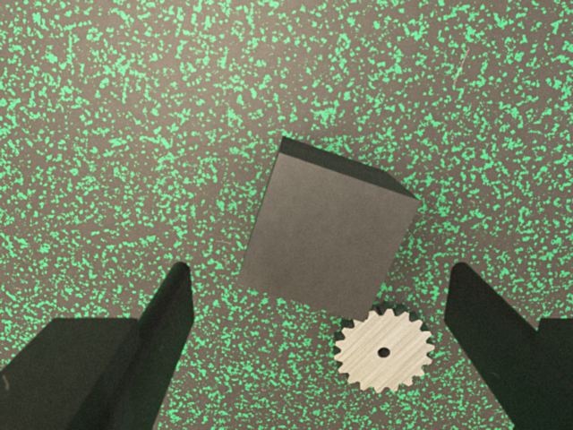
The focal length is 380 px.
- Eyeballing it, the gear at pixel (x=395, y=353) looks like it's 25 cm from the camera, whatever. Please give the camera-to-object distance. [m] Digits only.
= 0.205
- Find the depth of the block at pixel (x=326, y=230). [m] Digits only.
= 0.138
